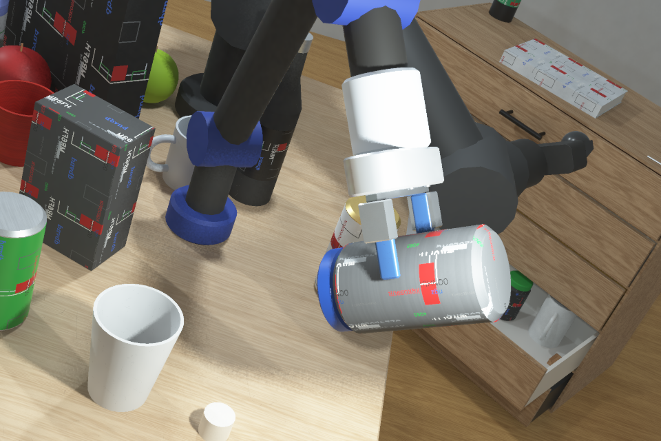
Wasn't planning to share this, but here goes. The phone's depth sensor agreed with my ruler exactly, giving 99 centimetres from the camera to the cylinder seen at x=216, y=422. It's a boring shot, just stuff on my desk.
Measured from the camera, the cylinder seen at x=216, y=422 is 99 centimetres away.
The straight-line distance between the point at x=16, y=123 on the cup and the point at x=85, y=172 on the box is 19.4 centimetres.
